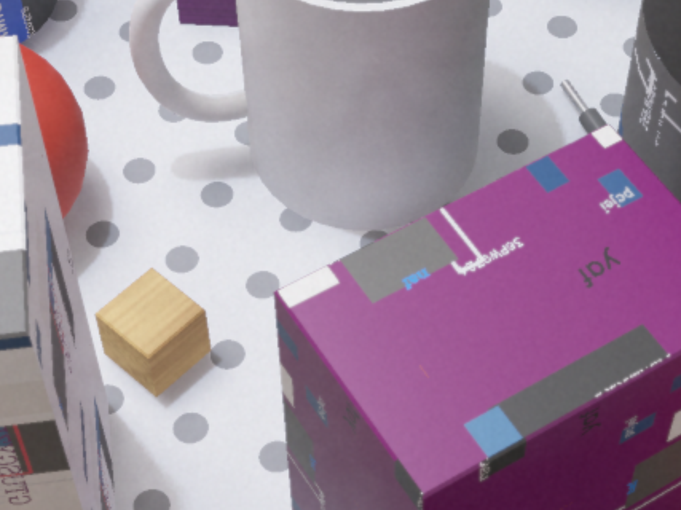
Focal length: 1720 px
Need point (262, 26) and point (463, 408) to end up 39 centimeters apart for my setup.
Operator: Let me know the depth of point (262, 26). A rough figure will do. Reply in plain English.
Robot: Point (262, 26) has a depth from the camera of 55 centimeters.
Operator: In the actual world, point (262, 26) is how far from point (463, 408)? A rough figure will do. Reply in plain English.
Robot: The 3D distance between point (262, 26) and point (463, 408) comes to 21 centimeters.
